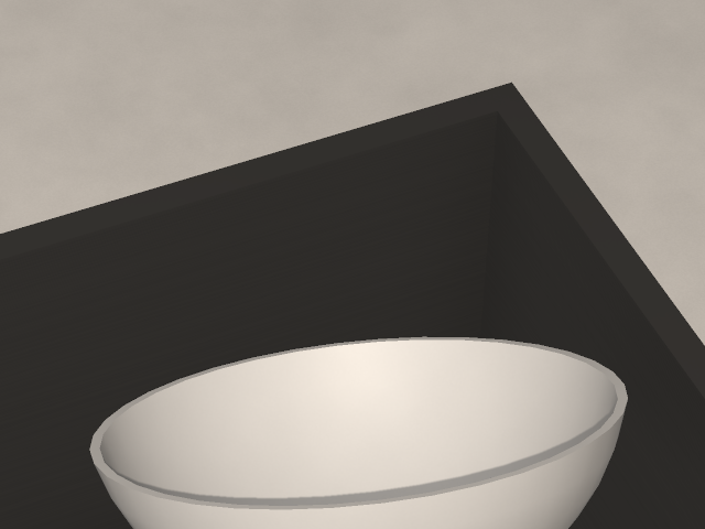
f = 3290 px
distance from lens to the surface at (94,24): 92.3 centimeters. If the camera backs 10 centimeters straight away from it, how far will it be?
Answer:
102.3 centimeters
